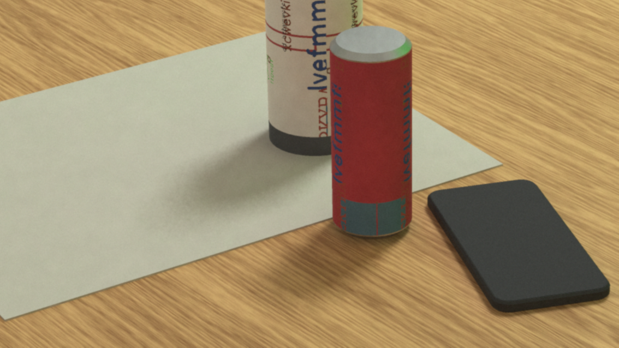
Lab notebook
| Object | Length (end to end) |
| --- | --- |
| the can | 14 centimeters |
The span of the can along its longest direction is 14 centimeters.
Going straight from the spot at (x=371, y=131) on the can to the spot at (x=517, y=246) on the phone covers 12 centimeters.
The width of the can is 5 centimeters.
